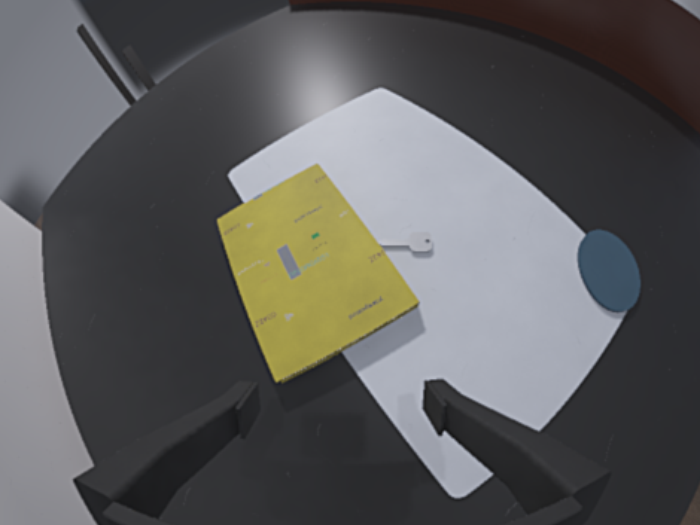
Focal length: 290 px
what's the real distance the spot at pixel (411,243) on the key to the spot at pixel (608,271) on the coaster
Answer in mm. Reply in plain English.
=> About 202 mm.
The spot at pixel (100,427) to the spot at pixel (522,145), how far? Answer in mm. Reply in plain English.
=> Roughly 609 mm in a straight line.
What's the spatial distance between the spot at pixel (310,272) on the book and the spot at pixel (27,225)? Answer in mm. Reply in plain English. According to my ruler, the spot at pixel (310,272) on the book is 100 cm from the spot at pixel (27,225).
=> Using the given value, 1000 mm.
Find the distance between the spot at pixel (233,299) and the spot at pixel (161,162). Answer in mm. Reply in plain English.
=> It comes to 324 mm.
